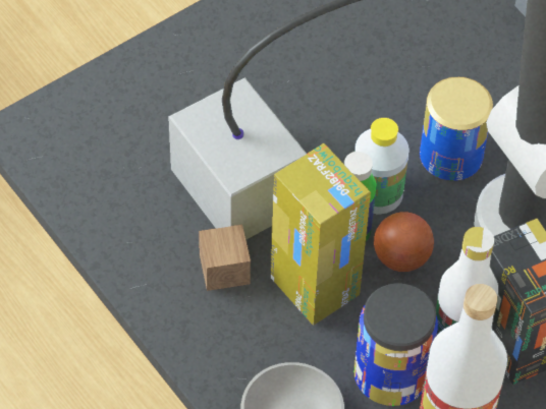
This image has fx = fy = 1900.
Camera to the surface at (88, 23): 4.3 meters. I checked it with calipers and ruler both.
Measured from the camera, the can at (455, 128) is 2.8 meters away.
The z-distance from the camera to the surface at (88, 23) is 4.3 meters.
